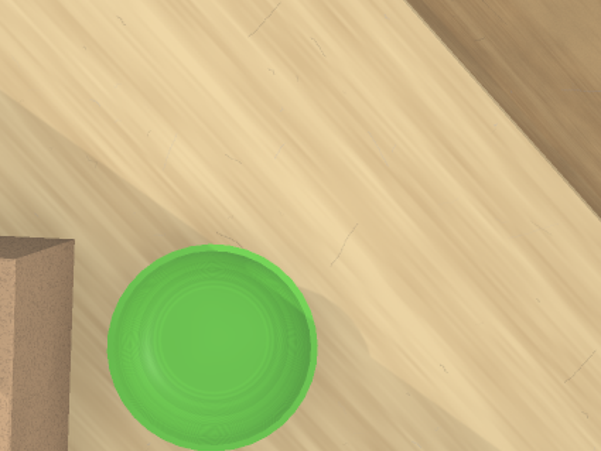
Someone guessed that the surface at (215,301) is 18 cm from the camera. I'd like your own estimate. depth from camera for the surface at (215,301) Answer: approx. 26.2 cm
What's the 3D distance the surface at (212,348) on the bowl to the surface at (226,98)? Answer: approx. 11.8 cm
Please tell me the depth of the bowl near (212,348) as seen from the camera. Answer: approx. 26.3 cm
